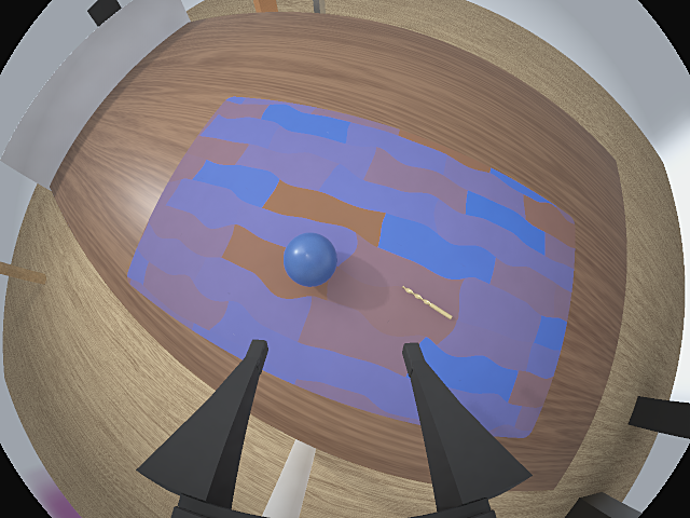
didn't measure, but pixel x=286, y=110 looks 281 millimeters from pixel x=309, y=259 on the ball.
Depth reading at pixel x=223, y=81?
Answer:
Roughly 366 millimeters.
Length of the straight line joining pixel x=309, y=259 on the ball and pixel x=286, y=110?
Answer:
Roughly 271 millimeters.
